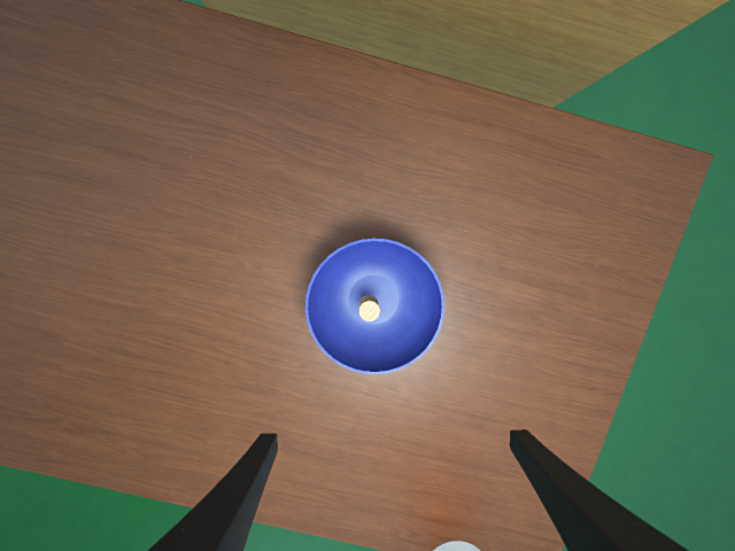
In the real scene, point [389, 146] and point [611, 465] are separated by 1.455 m, point to point.
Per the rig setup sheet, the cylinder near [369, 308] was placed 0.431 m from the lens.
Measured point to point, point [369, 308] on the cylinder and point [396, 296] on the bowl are 0.053 m apart.
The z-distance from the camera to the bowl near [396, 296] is 0.468 m.
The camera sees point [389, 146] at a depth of 0.446 m.
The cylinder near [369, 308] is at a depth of 0.431 m.
